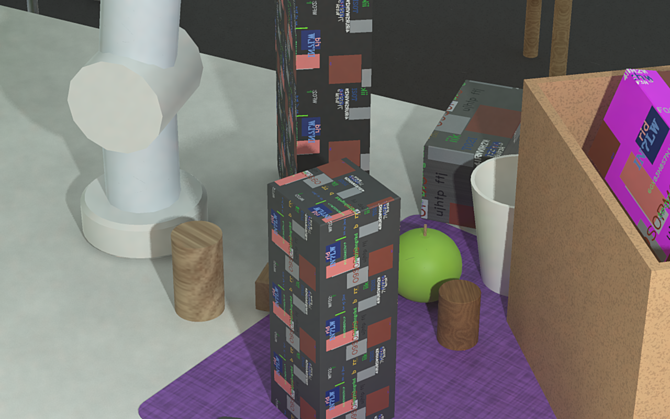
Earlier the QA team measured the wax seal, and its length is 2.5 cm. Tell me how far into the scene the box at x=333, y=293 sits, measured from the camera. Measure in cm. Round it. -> Its depth is about 117 cm.
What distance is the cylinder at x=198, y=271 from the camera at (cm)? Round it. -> Around 135 cm.
